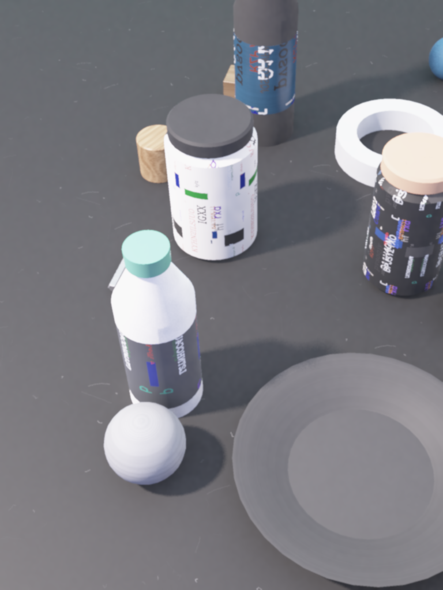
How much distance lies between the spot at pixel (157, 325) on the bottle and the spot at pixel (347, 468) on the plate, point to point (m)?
The Euclidean distance from the spot at pixel (157, 325) on the bottle to the spot at pixel (347, 468) on the plate measures 0.173 meters.
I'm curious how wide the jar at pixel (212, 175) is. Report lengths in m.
The width across the jar at pixel (212, 175) works out to 0.074 meters.
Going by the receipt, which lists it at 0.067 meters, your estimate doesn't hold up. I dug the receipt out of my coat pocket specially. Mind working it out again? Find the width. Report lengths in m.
Width-wise, the jar at pixel (212, 175) comes in at 0.067 meters.
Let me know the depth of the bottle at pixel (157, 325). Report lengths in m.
The depth at the bottle at pixel (157, 325) is 0.471 meters.
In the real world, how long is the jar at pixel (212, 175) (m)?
The span of the jar at pixel (212, 175) along its longest direction is 0.129 meters.
